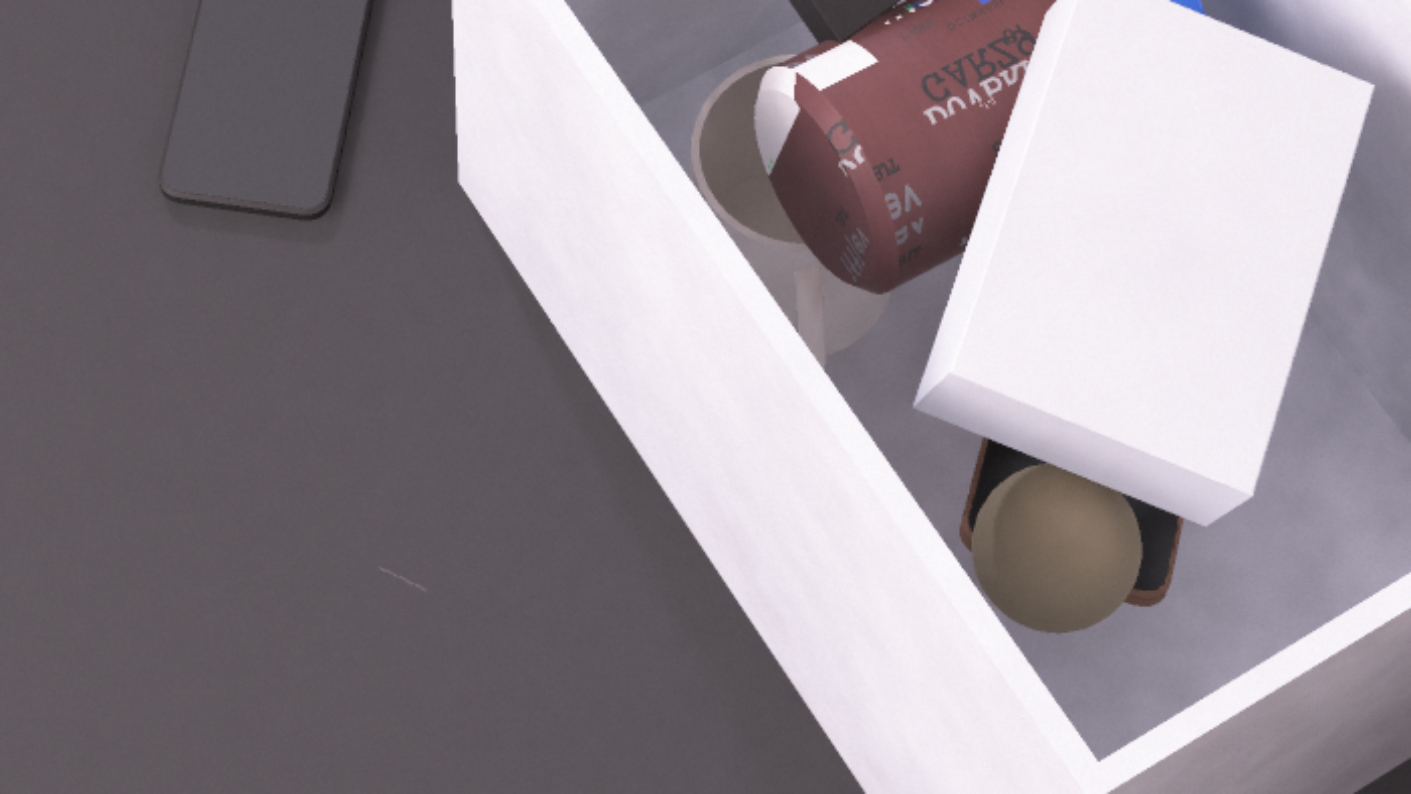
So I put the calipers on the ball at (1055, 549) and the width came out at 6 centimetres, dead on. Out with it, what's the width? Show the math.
True size ≈ 6.0 cm (as stated)
There's nothing to calculate: the width is 6.0 cm.
